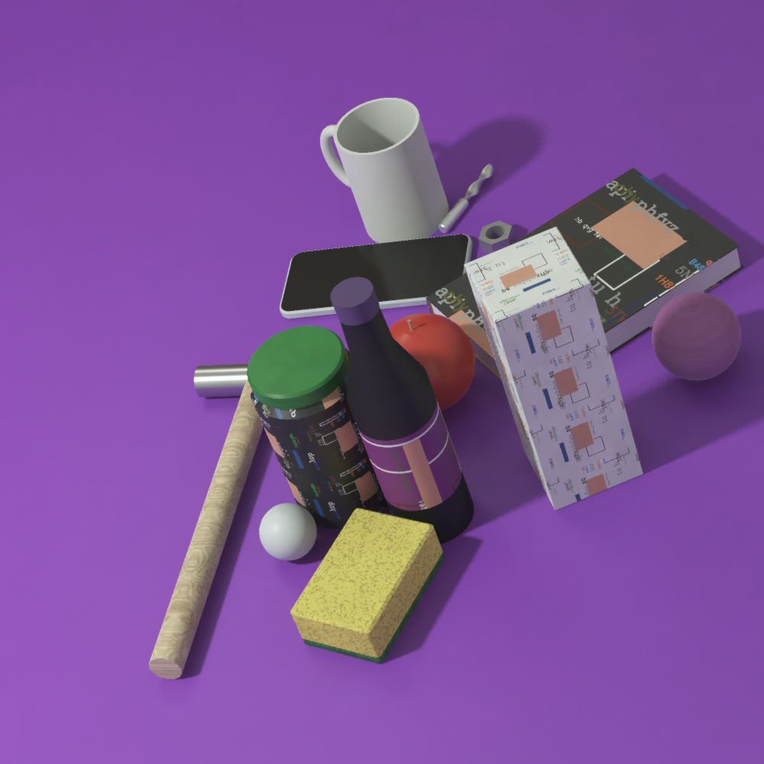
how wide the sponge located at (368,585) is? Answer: 0.08 m.
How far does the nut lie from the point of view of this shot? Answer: 1.88 m.
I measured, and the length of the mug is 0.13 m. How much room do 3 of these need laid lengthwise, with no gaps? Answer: 0.39 m.
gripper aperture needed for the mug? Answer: 0.08 m.
